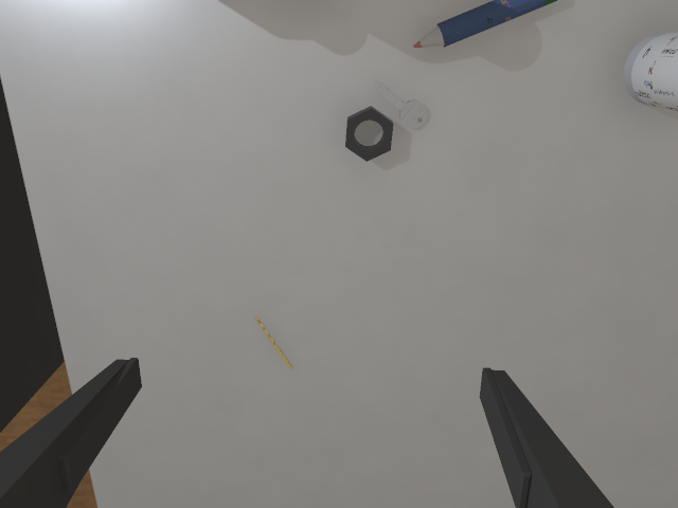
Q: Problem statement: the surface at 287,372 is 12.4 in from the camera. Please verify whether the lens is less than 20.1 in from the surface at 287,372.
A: Yes.
